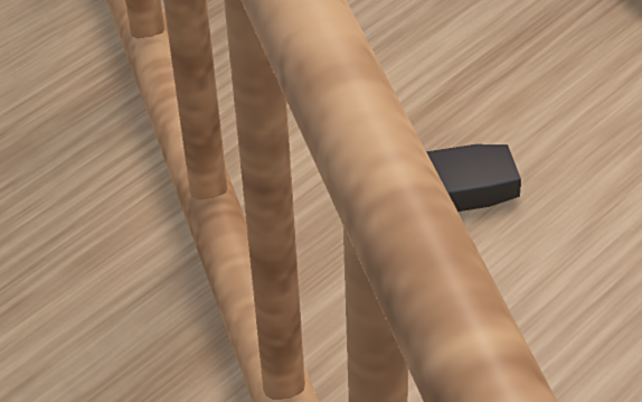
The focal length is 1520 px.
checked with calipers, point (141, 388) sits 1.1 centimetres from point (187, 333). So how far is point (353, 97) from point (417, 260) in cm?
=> It comes to 1.7 centimetres.
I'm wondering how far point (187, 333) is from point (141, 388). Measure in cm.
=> 1.1 centimetres, going by the figure you gave.
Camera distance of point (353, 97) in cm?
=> The camera is 11.8 centimetres from point (353, 97).
